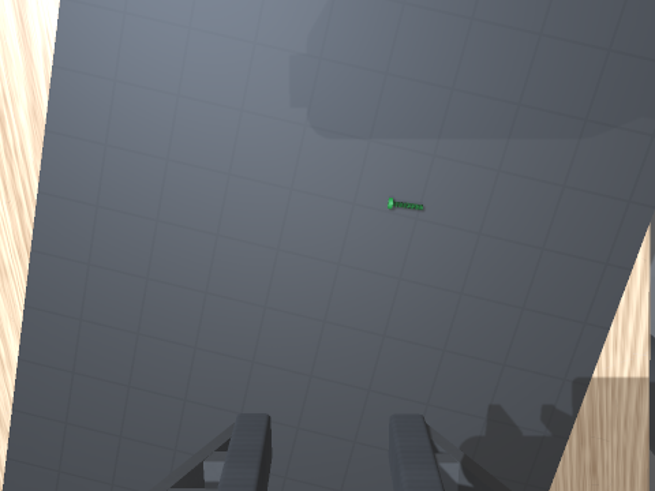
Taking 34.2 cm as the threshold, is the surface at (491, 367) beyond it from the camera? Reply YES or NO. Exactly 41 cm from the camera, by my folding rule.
YES

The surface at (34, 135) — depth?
roughly 38.7 cm

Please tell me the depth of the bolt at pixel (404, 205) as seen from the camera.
roughly 38.2 cm

